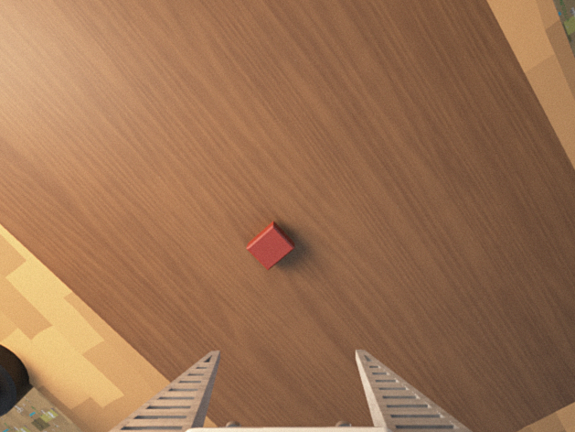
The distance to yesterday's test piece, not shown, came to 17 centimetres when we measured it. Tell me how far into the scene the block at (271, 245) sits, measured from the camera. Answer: 28 centimetres
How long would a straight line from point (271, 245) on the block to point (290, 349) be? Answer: 12 centimetres
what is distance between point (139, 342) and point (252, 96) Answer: 27 centimetres
